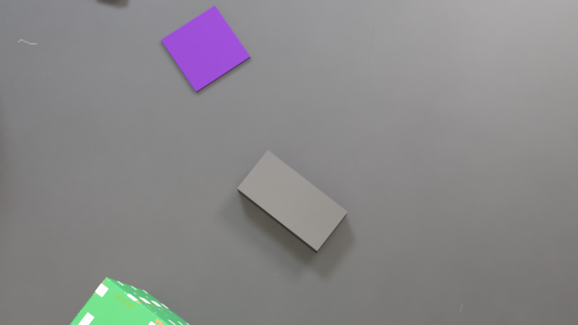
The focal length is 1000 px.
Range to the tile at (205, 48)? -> 74.9 centimeters
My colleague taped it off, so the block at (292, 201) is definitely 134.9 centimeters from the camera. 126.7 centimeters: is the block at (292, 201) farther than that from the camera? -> Yes
